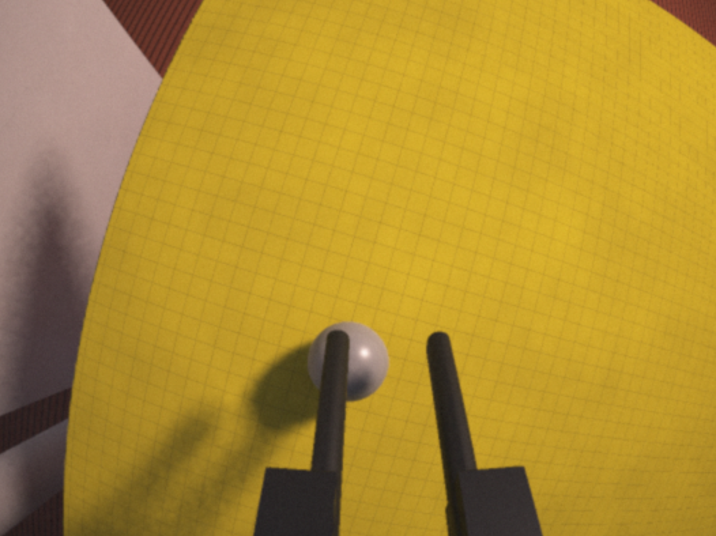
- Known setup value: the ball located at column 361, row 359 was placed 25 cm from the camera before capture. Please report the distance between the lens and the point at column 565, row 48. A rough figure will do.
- 32 cm
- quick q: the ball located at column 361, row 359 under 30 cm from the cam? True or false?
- true
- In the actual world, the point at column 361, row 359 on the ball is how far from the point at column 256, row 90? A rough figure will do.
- 22 cm
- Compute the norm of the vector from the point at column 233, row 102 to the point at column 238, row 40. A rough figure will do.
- 6 cm
